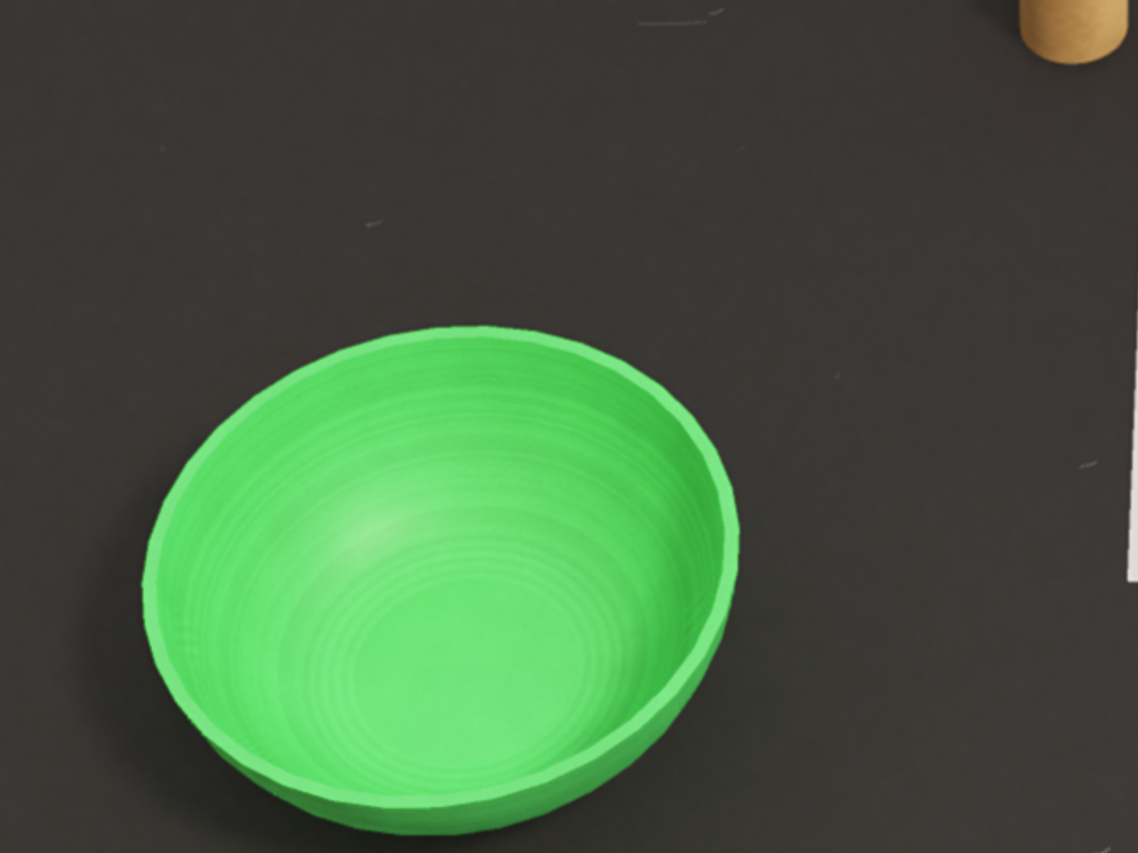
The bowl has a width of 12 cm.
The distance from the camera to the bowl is 79 cm.
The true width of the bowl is 12 cm.
